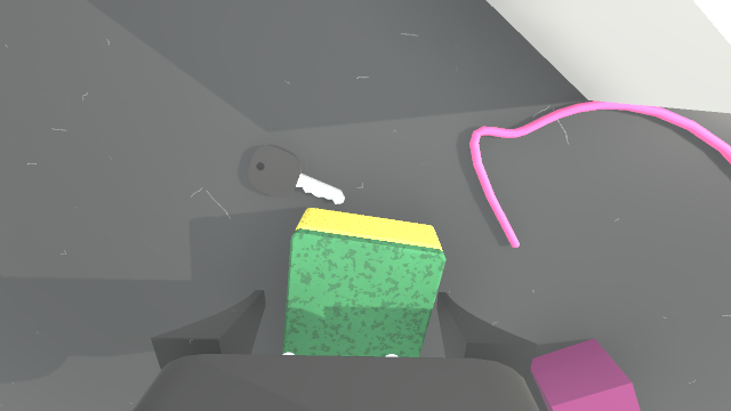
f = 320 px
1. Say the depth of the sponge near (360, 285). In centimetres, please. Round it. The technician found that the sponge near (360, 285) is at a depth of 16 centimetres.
16 centimetres
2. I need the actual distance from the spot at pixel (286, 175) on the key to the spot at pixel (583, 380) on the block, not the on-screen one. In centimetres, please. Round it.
21 centimetres
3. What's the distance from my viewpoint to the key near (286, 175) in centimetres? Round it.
17 centimetres
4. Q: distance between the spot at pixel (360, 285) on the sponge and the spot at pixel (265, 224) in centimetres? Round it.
7 centimetres
